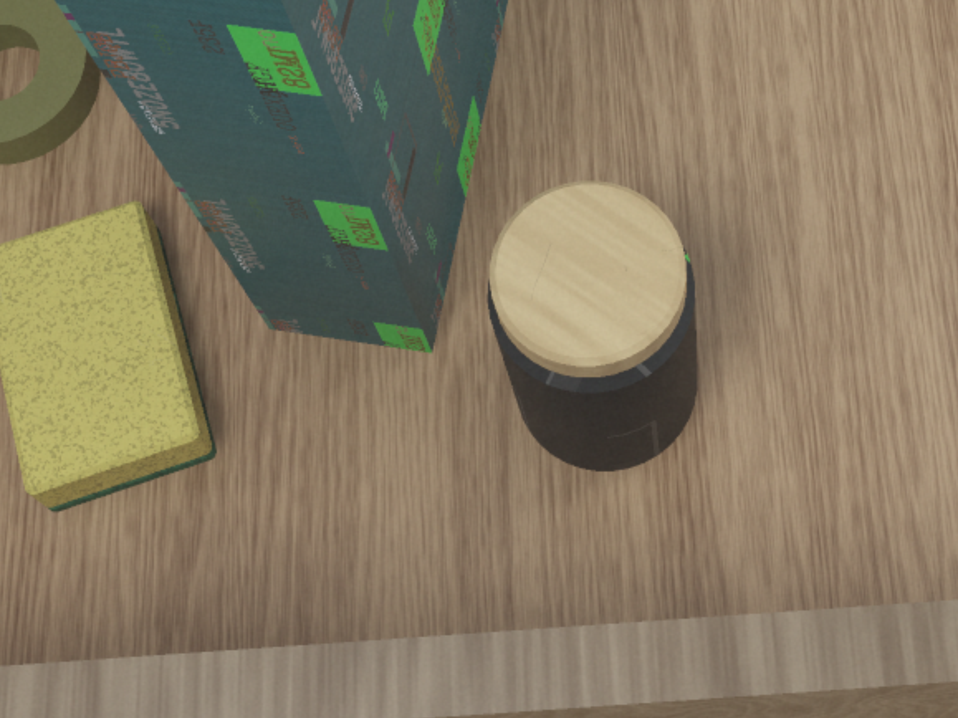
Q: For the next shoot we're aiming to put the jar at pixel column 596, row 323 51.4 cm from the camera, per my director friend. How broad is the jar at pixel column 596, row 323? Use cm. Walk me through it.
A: Depth: about 57.6 cm
Endpoints: (493, 325), (695, 325)
Size in pixels = 695 - 493 = 202 px
Focal length: about 1940 px
Real size = depth * size in pixels / focal length = 57.6 * 202 / 1940 = 6.0 cm
